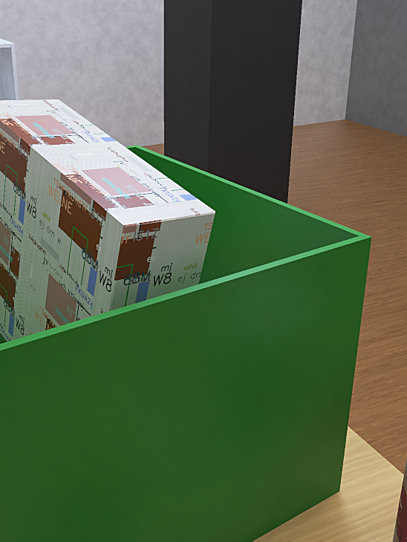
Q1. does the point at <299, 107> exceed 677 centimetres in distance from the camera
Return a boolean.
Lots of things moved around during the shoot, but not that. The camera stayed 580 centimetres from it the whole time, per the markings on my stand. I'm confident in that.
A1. false

